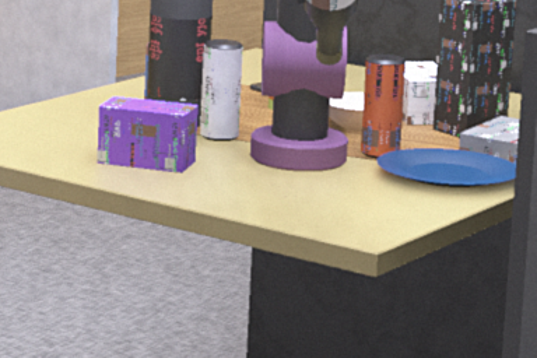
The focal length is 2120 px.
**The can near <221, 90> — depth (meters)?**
2.89 m

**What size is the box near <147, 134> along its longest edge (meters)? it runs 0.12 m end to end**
0.12 m

